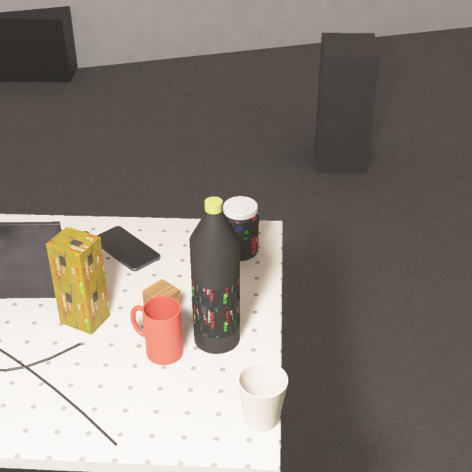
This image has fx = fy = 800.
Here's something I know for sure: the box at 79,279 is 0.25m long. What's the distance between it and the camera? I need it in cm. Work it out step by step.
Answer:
Physical size = 25.0 cm (your figure)
Edge pixels: (71, 228), (85, 332)
Size in pixels = √((85 - 71)² + (332 - 228)²) = 105 px
Depth = focal length · physical size / size in pixels = 800 · 25.0 / 105 = 190.5 cm
